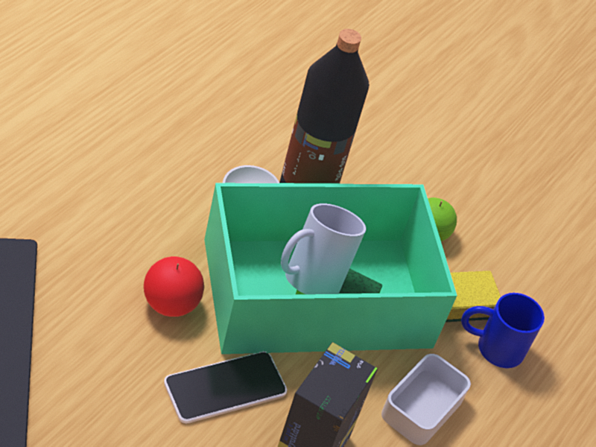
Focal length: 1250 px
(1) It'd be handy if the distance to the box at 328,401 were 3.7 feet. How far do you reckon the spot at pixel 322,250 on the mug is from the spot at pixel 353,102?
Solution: I get 0.7 feet.
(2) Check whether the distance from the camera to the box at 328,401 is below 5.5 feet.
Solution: Yes
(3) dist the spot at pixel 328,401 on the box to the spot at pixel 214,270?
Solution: Around 1.1 feet.
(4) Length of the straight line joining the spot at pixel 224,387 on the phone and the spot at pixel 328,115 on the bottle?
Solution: Roughly 1.3 feet.
